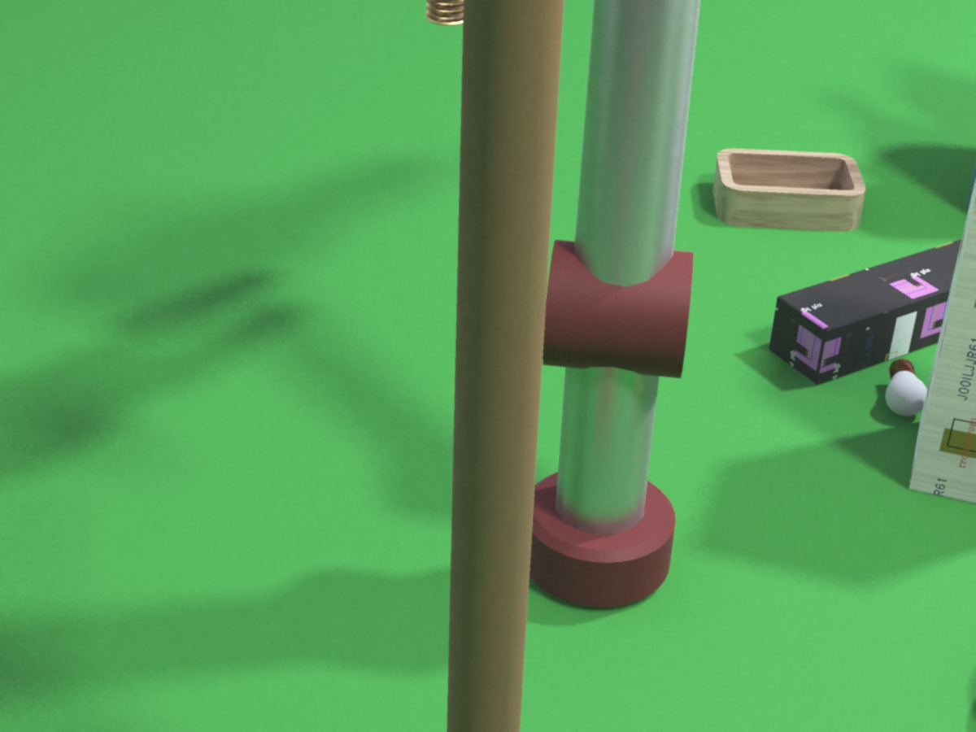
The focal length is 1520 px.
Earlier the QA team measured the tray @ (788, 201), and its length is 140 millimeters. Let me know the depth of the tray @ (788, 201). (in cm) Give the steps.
Actual size = 14.0 cm (your figure)
Edge pixels: (713, 186), (864, 193)
Size in pixels = sqrt((864 - 713)^2 + (193 - 186)^2) = 151 px
Depth = focal length * actual size / size in pixels = 1520 * 14.0 / 151 = 140.9 cm
